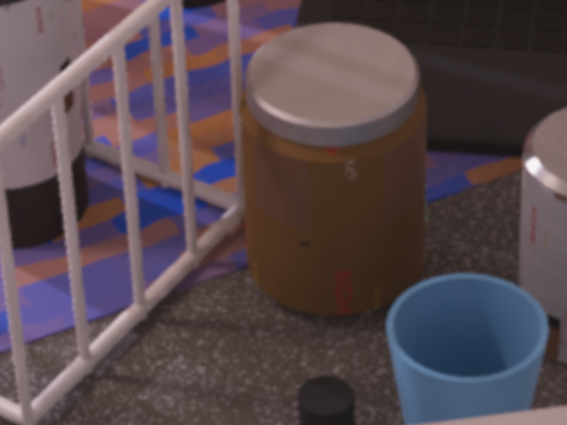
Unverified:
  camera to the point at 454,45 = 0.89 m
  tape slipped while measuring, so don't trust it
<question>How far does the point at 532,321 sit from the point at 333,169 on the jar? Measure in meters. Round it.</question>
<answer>0.12 m</answer>
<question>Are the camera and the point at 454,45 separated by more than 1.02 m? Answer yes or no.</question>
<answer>Yes</answer>
